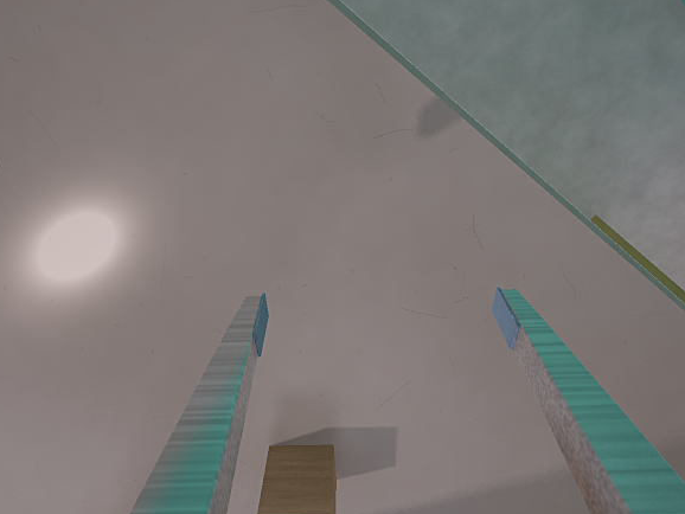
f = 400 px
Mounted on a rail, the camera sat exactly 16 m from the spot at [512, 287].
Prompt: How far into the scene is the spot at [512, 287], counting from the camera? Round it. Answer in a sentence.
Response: Roughly 16 centimeters. The 16 m figure must have the wrong number or unit.

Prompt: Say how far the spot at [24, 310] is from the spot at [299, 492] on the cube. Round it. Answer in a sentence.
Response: I'd say 15 centimeters.

